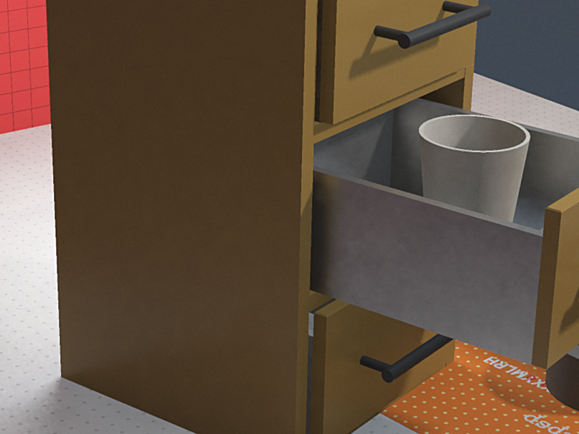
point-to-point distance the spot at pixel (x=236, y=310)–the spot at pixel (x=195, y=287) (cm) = 4
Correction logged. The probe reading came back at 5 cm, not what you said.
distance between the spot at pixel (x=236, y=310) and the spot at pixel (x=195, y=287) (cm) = 5
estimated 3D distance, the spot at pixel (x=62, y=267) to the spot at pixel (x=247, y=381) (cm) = 24
